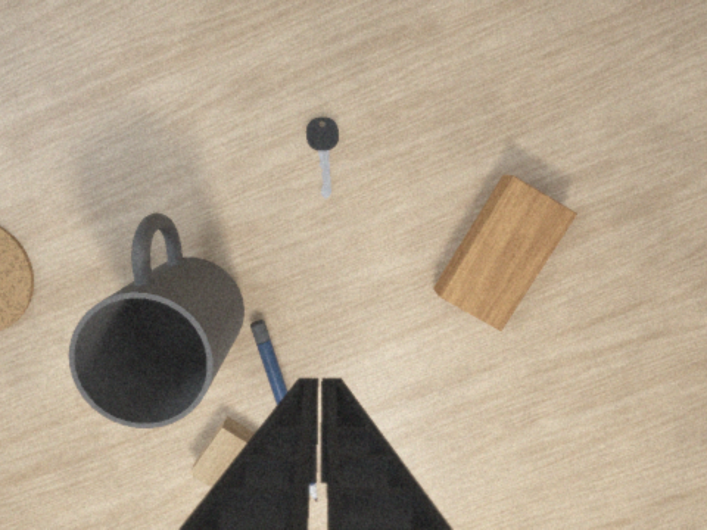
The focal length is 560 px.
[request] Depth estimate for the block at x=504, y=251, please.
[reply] 37.3 cm
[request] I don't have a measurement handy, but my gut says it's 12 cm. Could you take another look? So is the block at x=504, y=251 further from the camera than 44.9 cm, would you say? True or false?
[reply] false
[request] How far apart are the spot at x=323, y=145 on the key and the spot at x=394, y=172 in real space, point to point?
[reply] 5.2 cm
